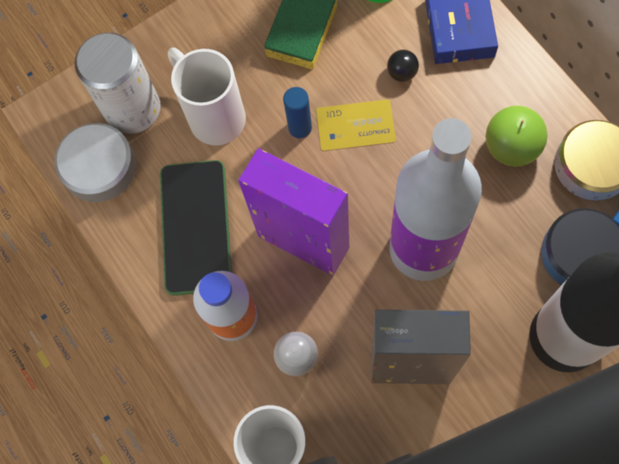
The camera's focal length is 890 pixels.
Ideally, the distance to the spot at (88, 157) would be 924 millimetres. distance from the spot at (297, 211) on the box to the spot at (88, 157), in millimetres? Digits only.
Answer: 300
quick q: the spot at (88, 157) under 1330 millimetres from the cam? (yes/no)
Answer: yes
